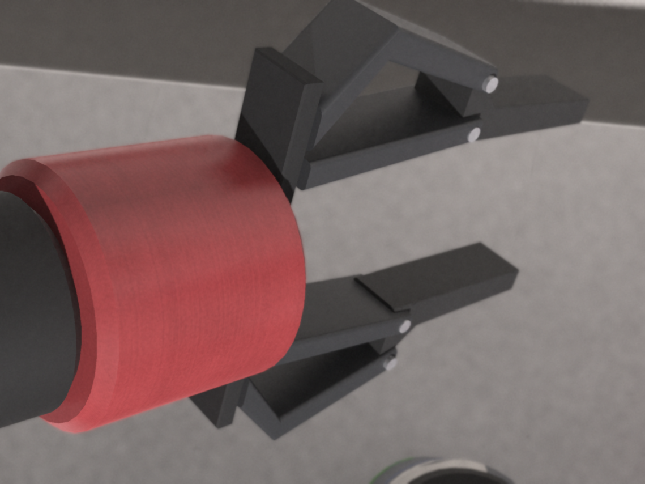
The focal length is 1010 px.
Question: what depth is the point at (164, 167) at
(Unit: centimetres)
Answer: Approximately 22.4 cm.

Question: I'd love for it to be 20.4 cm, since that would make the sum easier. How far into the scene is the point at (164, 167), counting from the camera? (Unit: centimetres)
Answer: Somewhere near 22.4 cm.

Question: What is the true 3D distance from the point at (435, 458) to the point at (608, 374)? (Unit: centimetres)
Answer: approx 14.8 cm

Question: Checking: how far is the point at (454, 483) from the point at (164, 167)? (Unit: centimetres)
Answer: They're about 24.5 cm apart.

